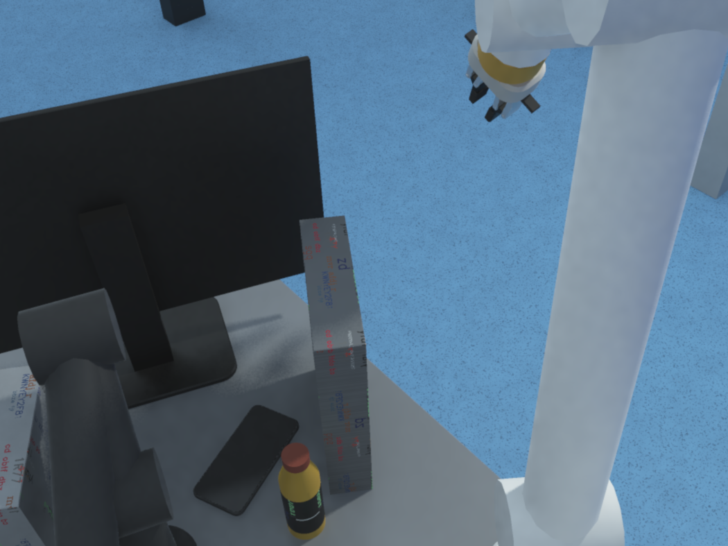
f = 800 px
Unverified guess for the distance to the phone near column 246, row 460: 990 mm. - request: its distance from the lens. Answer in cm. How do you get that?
Actual size ~ 14.6 cm
Edge pixels: (215, 505), (277, 412)
Apparent size = sqrt((277 - 215)**2 + (505 - 412)**2) = 112 px
Distance = focal length * actual size / apparent size = 800 * 14.6 / 112 = 104.3 cm
